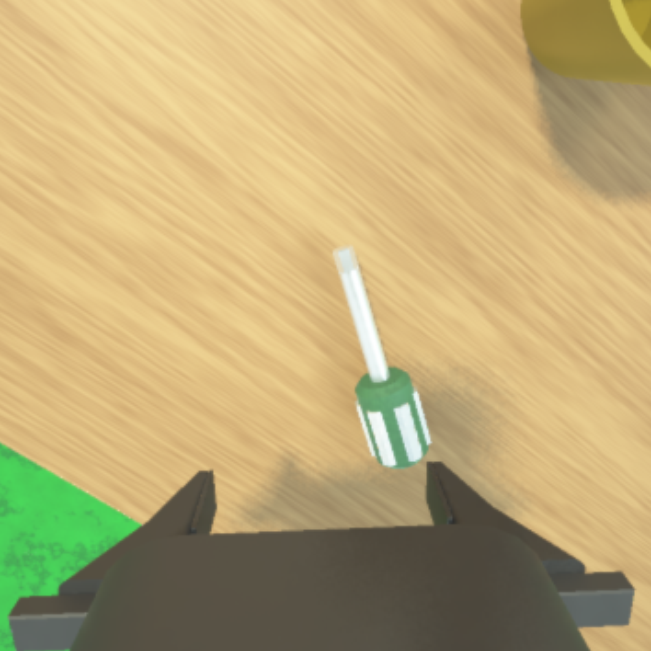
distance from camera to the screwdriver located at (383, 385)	24 cm
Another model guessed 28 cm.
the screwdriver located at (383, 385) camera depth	24 cm
